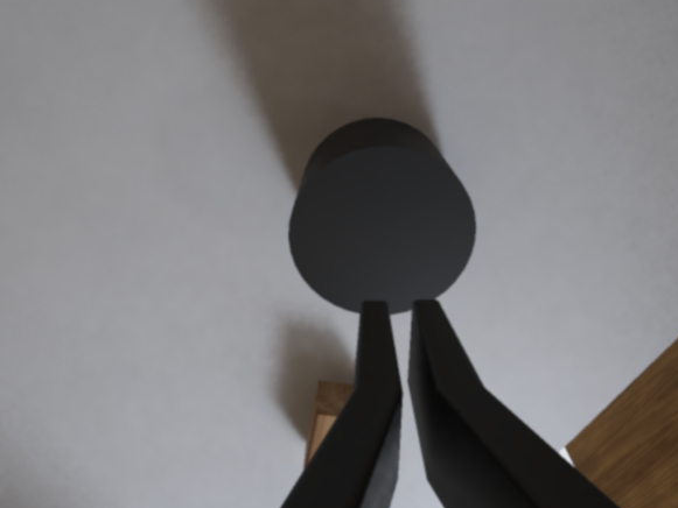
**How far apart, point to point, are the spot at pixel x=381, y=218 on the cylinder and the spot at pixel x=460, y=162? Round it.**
6 cm

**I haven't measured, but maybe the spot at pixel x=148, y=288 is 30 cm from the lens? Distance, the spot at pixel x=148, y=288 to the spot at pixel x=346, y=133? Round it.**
12 cm

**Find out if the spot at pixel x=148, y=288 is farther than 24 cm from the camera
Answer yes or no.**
no

